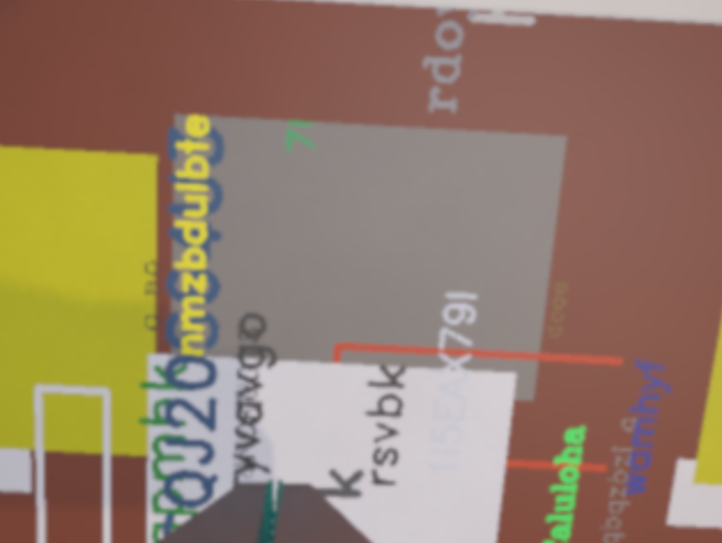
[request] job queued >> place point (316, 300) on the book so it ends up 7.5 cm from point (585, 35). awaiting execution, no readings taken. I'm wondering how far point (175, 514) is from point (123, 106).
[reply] ~7.1 cm
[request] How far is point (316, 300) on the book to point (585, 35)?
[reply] ~6 cm
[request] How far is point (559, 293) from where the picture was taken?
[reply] ~14.4 cm
